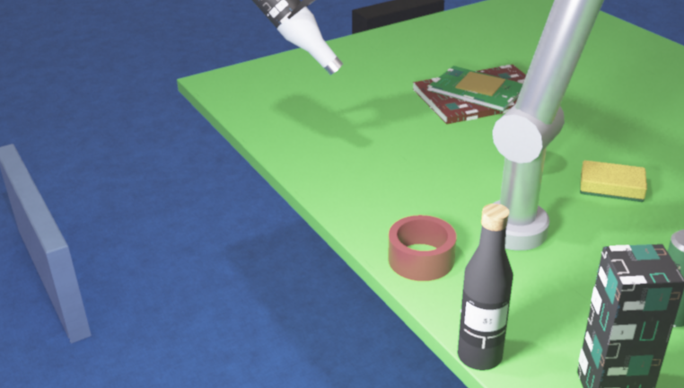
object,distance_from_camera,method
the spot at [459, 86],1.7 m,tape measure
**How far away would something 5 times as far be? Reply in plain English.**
That comes to 8.5 m.

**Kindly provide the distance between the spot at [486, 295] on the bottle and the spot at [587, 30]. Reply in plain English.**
The Euclidean distance from the spot at [486, 295] on the bottle to the spot at [587, 30] measures 0.383 m.

